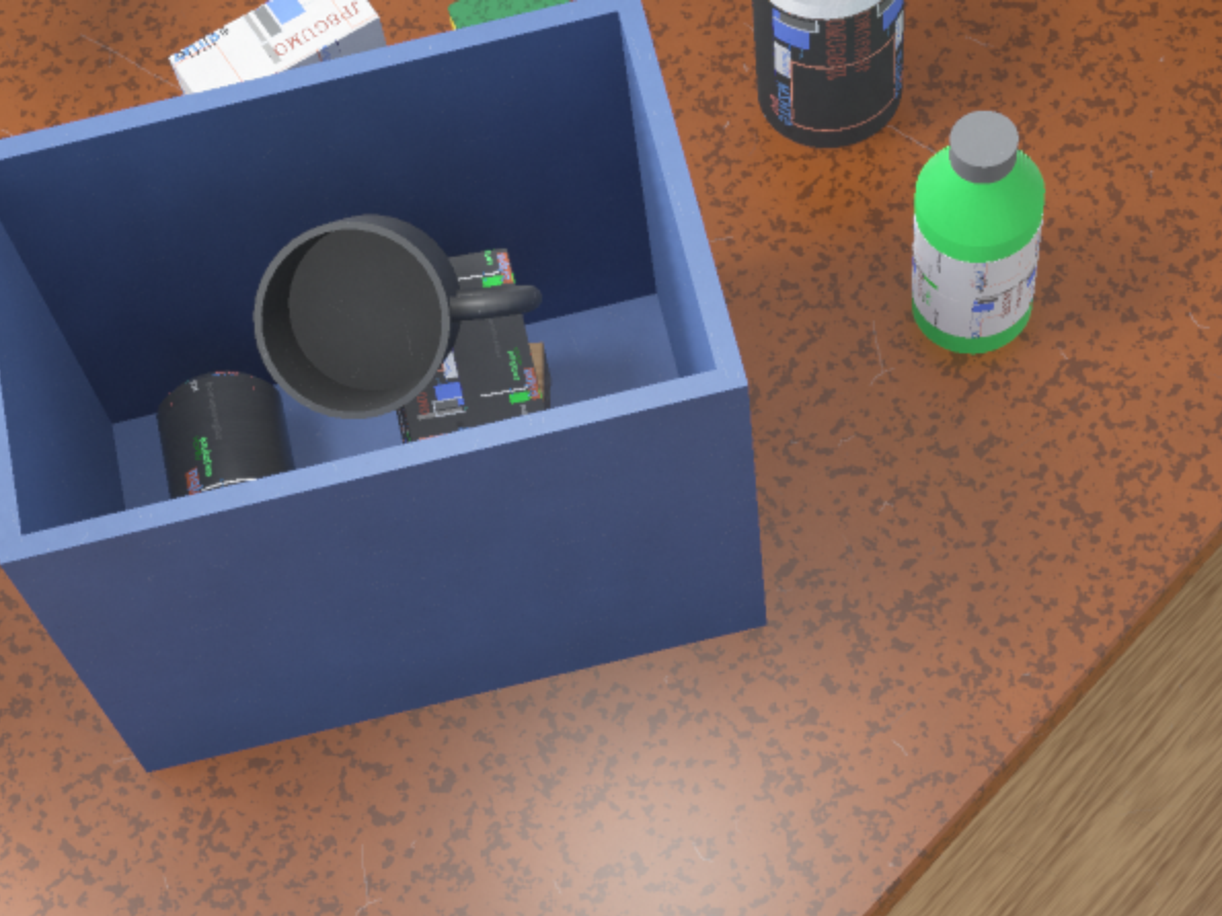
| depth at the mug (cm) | 110 |
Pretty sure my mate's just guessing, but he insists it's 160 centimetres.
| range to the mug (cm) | 110 |
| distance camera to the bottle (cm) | 113 |
